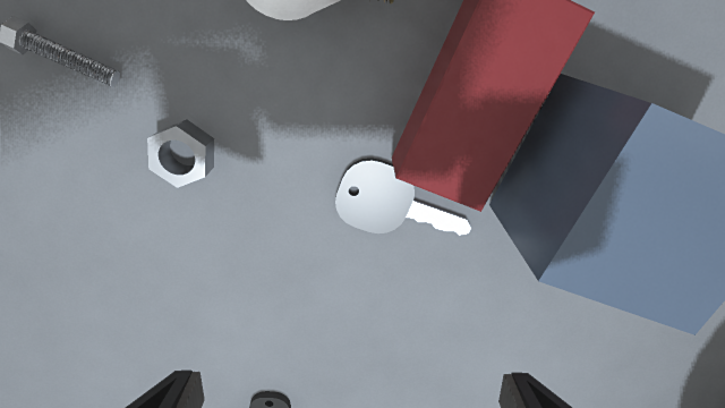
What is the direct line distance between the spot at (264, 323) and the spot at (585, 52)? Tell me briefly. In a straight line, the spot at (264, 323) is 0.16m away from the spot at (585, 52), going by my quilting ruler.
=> Straight line: 0.16m.
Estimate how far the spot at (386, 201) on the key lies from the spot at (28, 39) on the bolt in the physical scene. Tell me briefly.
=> Straight line: 0.126m.
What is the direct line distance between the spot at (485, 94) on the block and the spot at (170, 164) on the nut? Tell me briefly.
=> I get 0.108m.
